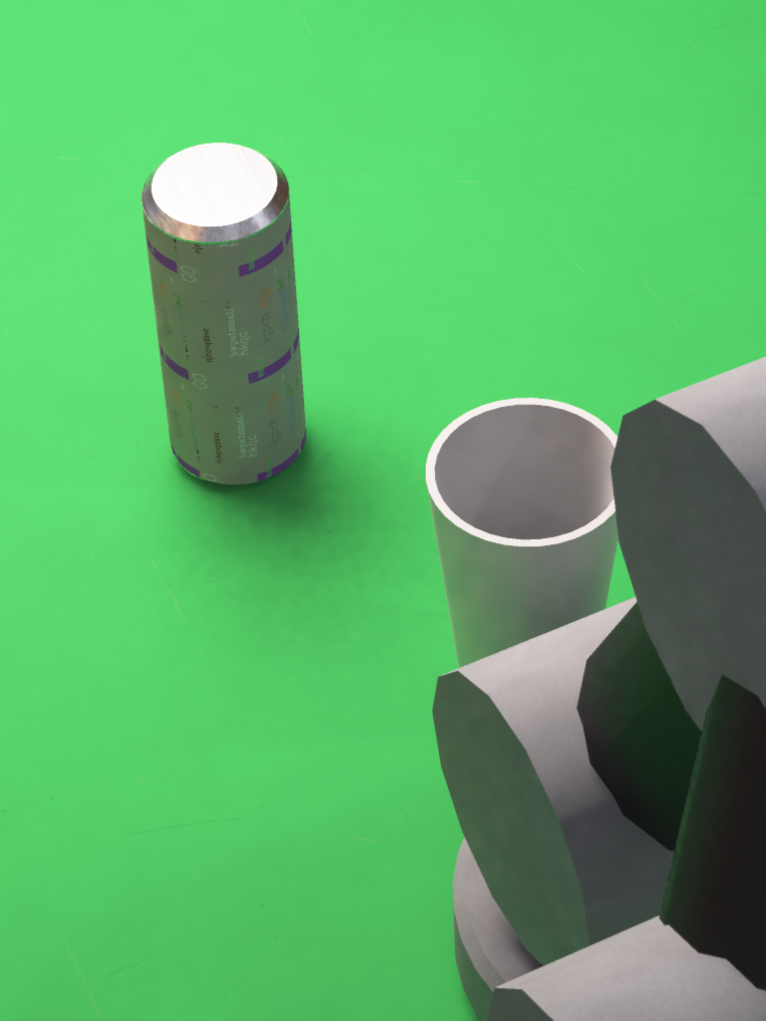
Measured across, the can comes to 0.052m.
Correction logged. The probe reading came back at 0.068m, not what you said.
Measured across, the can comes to 0.068m.
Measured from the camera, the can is 1.441m away.
